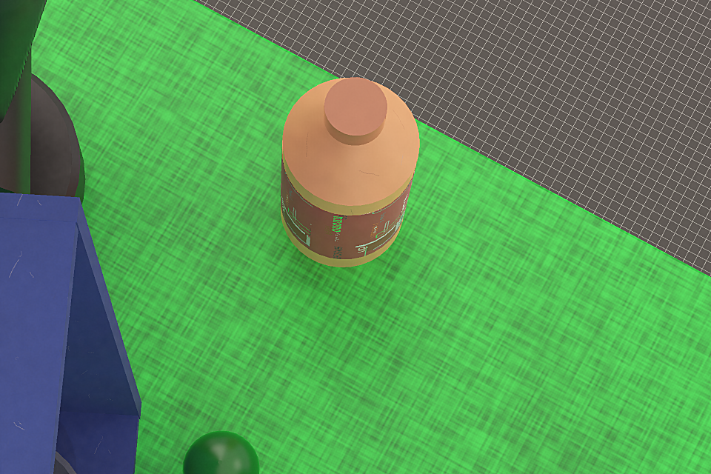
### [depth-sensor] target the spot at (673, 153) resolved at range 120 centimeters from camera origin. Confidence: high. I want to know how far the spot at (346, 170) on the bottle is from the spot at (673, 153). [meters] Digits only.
0.632

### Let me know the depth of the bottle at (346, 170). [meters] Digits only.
0.611

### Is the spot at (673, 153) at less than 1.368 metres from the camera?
yes

